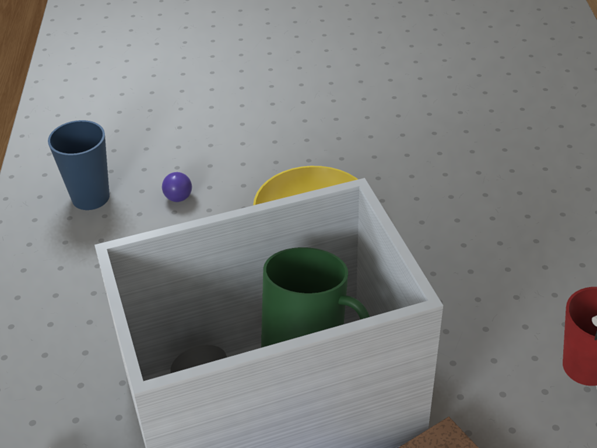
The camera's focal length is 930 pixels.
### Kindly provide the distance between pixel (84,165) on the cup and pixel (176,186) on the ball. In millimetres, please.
About 130 mm.

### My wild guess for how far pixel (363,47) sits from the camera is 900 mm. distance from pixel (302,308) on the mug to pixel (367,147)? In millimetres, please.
About 535 mm.

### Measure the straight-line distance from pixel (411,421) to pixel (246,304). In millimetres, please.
About 231 mm.

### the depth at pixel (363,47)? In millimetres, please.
About 1620 mm.

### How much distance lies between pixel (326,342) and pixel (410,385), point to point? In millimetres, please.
About 142 mm.

